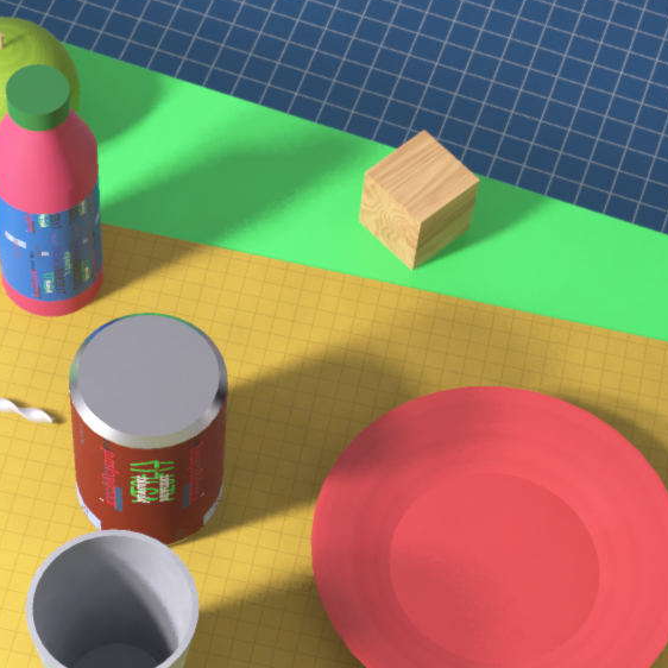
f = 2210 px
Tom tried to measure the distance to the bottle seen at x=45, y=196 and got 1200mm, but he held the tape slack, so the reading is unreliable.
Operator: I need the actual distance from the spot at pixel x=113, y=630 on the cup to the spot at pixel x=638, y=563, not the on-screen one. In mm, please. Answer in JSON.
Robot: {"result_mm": 264}
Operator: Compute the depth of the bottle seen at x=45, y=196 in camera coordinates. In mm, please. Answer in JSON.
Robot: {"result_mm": 1078}
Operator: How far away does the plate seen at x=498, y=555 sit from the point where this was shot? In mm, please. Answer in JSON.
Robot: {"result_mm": 1108}
